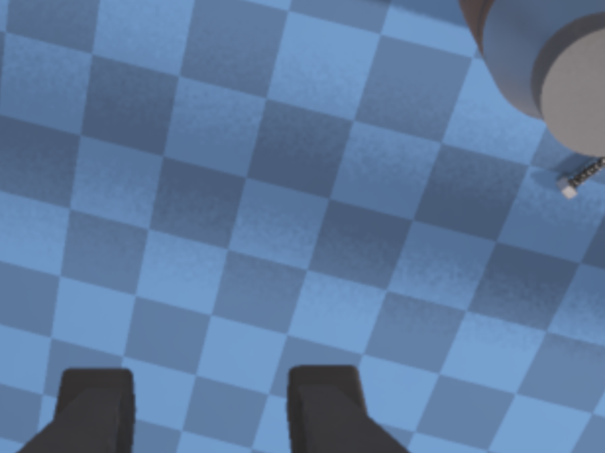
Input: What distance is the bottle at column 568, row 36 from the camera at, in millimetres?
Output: 195 mm.
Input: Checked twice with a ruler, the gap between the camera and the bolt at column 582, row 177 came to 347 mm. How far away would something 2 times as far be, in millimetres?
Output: 694 mm.
